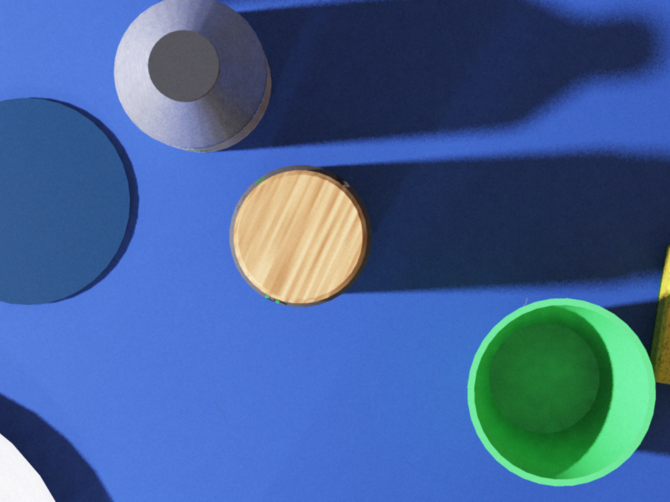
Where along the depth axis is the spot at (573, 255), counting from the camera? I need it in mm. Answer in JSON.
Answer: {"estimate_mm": 1203}
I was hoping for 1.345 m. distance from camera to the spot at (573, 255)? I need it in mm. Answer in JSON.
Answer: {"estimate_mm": 1203}
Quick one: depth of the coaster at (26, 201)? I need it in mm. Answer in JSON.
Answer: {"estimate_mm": 1196}
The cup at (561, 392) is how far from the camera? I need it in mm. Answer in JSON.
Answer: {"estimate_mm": 1200}
